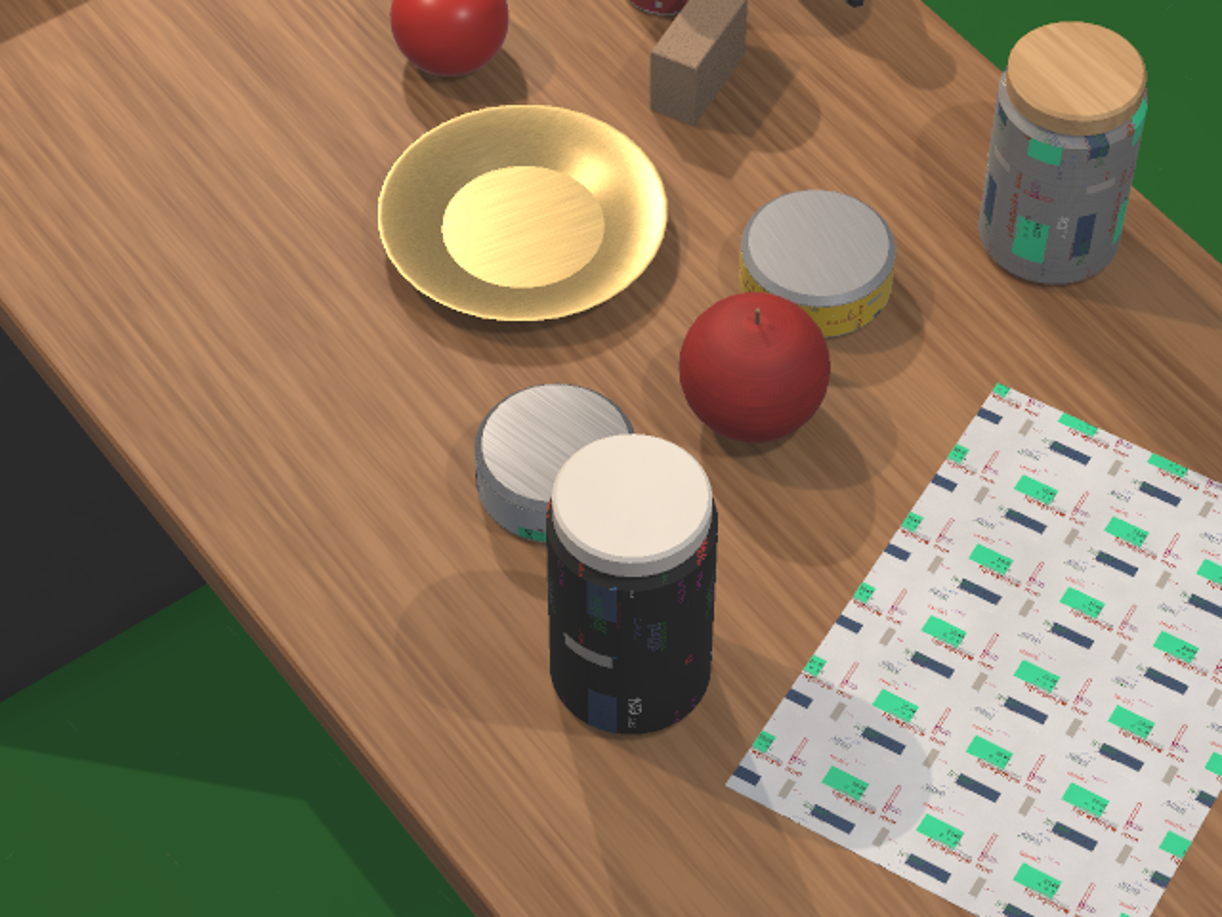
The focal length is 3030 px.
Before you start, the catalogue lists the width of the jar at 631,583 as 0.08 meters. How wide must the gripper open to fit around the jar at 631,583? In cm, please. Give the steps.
Actual size = 8.0 cm (given)
So the width is 8.0 cm.
